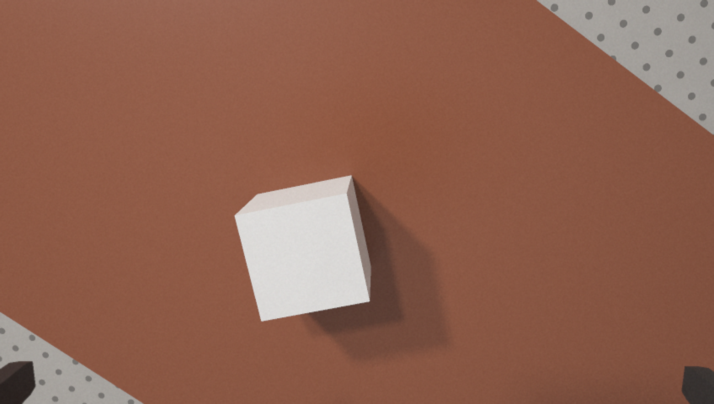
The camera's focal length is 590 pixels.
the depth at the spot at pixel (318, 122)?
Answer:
21.3 centimetres
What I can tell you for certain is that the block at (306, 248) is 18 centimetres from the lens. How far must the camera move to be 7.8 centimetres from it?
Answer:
10.2 centimetres
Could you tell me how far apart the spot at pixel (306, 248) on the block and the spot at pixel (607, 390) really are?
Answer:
13.1 centimetres
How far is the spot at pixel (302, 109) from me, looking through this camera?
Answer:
20.6 centimetres
